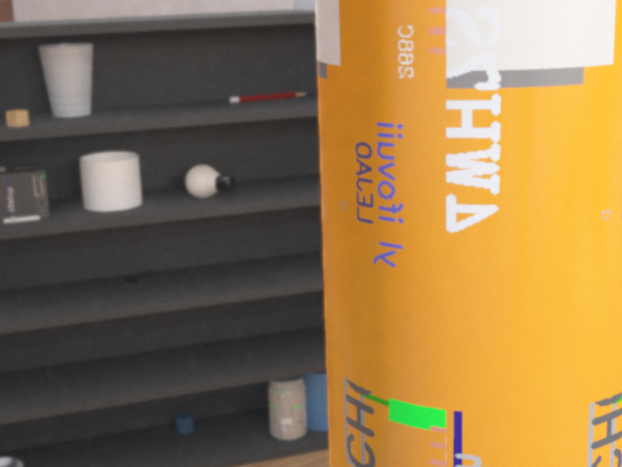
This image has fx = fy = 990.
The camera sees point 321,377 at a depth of 1.735 m.
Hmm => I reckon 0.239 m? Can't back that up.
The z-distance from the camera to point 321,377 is 1.735 m.
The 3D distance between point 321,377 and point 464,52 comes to 1.587 m.
